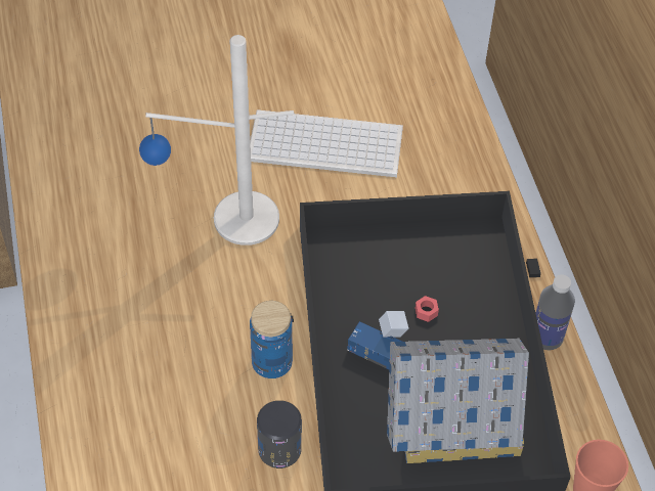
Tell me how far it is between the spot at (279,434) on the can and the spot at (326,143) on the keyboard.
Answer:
Estimated: 2.3 feet.
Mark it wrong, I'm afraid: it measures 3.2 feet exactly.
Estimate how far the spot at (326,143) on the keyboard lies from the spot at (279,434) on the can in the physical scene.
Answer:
I get 3.2 feet.
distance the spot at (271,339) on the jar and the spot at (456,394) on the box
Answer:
It comes to 1.5 feet.
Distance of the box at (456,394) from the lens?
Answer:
9.6 feet.
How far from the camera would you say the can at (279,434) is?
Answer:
It's 9.6 feet away.
